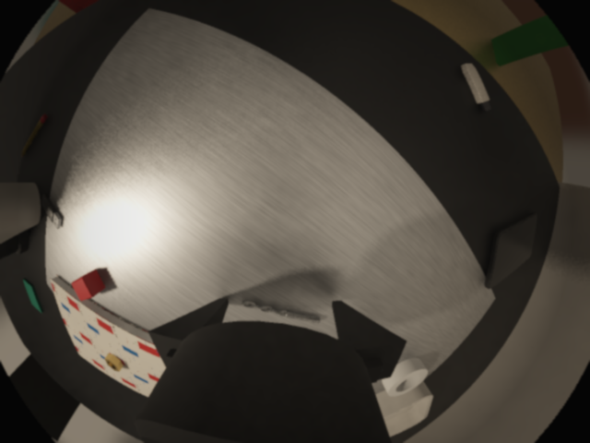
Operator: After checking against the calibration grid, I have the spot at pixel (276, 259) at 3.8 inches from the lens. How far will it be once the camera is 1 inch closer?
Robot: It works out to 2.8 inches.
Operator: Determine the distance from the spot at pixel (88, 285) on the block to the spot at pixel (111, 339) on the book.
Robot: Straight line: 2.1 inches.
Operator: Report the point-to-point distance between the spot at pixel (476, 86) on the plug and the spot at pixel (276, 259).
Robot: It comes to 7 inches.
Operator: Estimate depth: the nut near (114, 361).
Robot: That's 3.6 inches.
